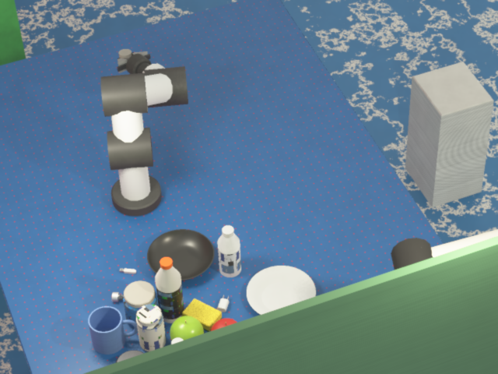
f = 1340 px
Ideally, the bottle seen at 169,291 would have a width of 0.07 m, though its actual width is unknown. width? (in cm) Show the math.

Distance ~ 330.4 cm
Edges: (156, 291), (181, 288)
Apparent size = sqrt((181 - 156)**2 + (291 - 288)**2) = 25 px
Physical size = distance * apparent size / focal length = 330.4 * 25 / 1340 = 6.2 cm
